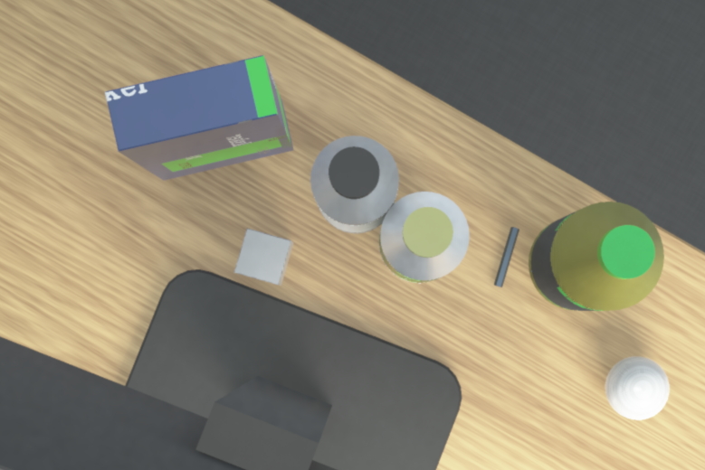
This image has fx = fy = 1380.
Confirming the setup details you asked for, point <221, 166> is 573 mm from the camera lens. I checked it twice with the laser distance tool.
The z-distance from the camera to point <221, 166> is 573 mm.
